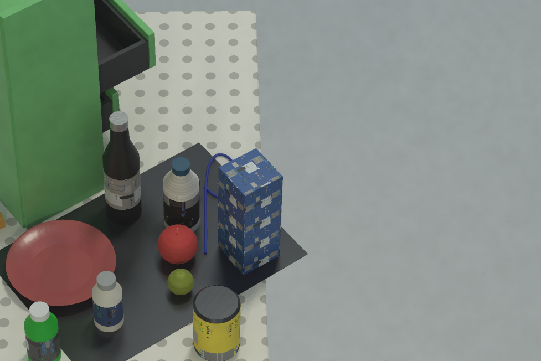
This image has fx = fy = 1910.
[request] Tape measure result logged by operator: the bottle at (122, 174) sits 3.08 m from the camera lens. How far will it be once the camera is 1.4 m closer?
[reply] 1.68 m.
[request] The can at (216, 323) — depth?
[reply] 2.92 m.
